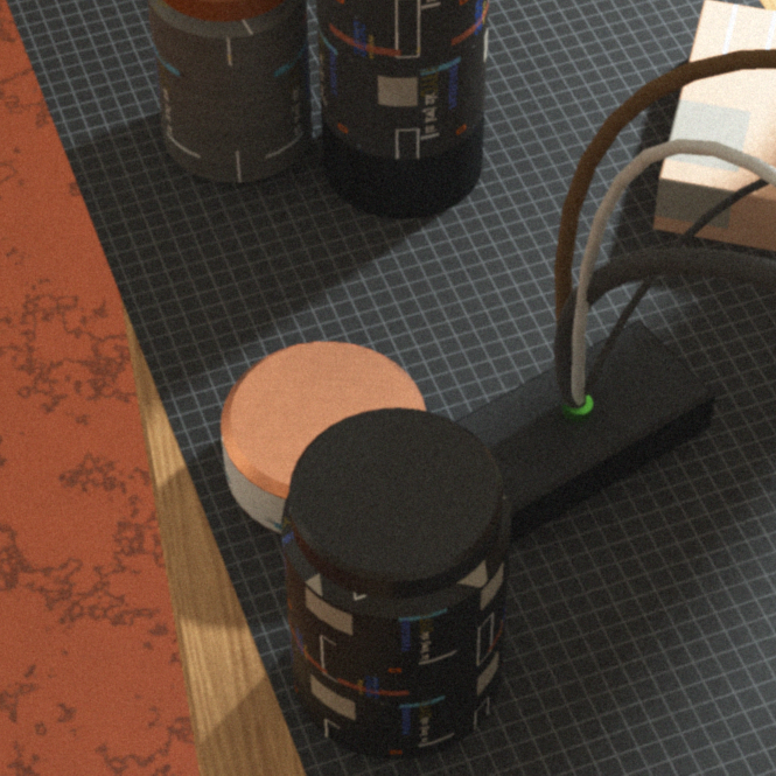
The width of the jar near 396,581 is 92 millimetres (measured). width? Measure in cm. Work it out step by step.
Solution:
Physical size = 9.2 cm (from the question)
There's nothing to calculate: the width is 9.2 cm.
